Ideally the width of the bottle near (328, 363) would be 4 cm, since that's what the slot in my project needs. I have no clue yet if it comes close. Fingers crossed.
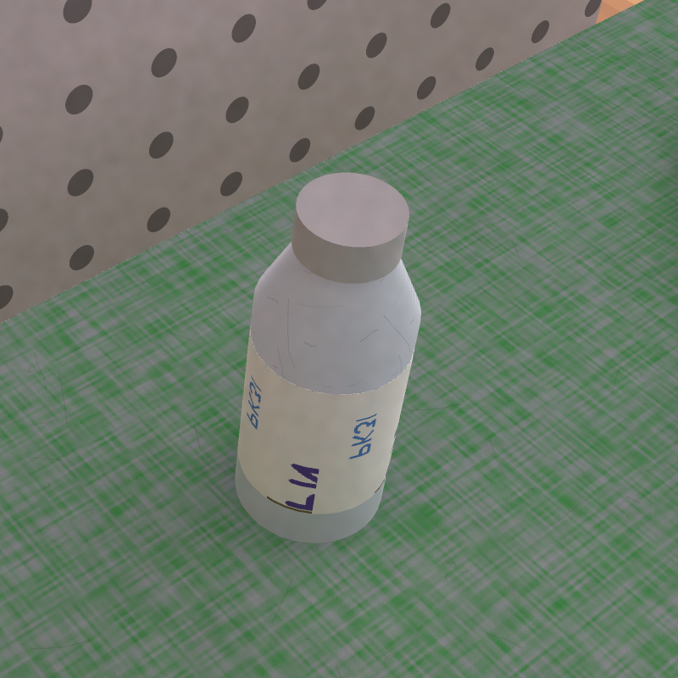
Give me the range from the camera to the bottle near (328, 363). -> ~39 cm
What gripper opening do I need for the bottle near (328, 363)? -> ~5 cm
